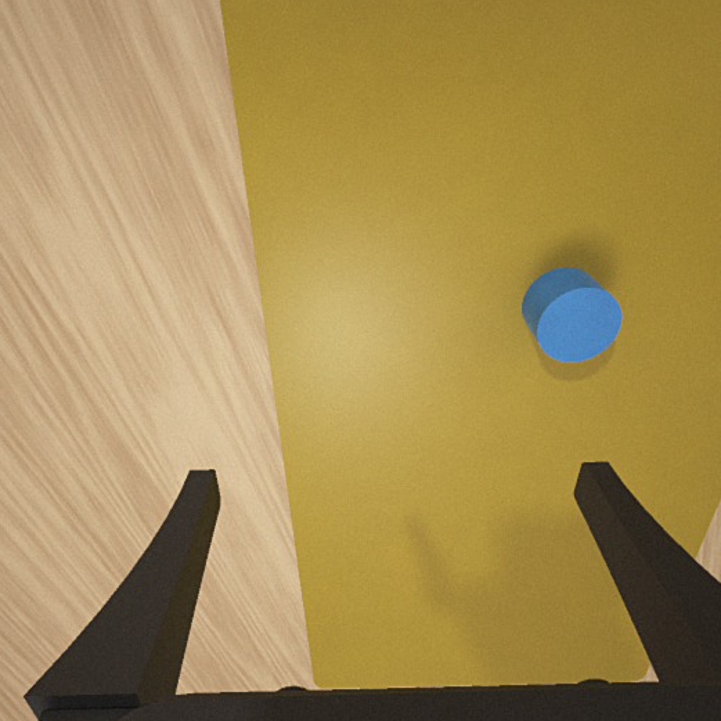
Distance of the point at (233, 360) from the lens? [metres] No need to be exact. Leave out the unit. 0.26
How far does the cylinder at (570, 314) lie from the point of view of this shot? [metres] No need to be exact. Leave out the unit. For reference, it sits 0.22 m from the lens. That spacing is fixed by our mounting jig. 0.22
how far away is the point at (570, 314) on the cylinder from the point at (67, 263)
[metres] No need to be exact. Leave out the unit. 0.22
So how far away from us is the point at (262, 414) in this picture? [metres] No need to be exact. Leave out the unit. 0.28
